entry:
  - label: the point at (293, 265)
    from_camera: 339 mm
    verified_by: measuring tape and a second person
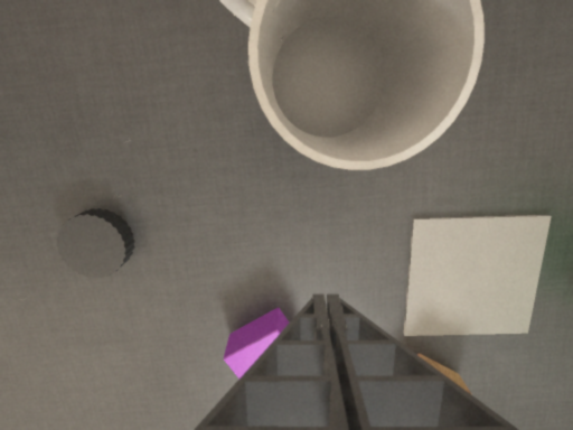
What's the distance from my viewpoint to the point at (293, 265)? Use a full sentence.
Along the camera's viewing axis, the point at (293, 265) is 339 mm out.
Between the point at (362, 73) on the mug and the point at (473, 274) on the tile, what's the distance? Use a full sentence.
A string stretched from the point at (362, 73) on the mug to the point at (473, 274) on the tile would measure 215 mm.
